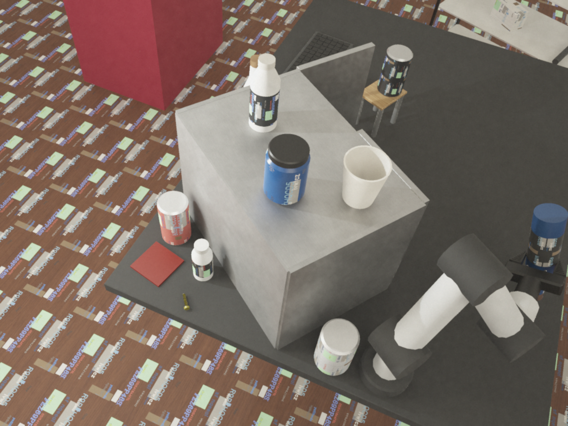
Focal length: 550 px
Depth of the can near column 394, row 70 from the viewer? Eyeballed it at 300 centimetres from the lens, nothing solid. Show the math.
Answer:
Real size ~ 13.3 cm
Endpoints: (387, 96), (402, 45)
Apparent size = sqrt((402 - 387)**2 + (96 - 45)**2) = 53 px
Depth = focal length * real size / apparent size = 550 * 13.3 / 53 = 138.0 cm
